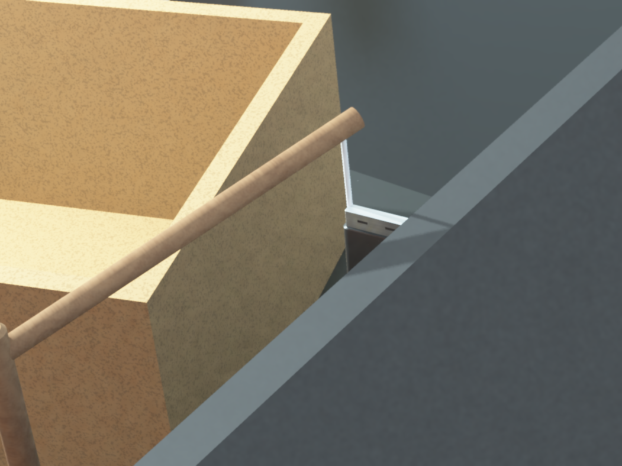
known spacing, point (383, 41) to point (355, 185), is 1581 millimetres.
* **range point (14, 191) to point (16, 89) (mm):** 91
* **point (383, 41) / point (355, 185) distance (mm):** 1581
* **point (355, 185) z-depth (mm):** 1292
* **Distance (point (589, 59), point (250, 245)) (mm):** 265
